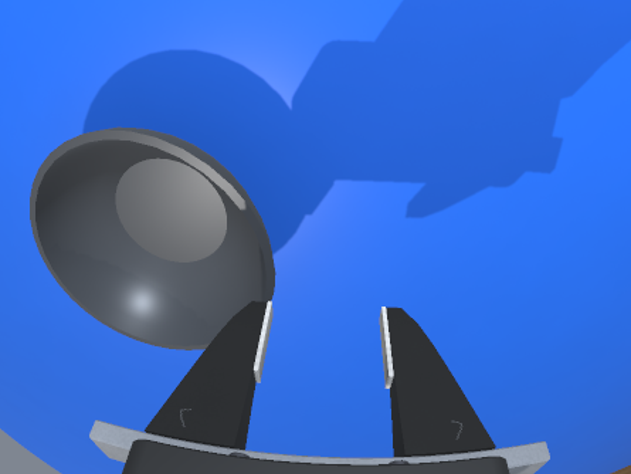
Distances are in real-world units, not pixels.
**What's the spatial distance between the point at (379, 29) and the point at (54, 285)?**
Just about 8.6 inches.

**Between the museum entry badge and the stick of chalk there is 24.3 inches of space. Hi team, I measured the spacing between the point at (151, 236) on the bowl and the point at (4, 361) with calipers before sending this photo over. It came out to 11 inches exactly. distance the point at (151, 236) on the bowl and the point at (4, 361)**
It comes to 11 inches.

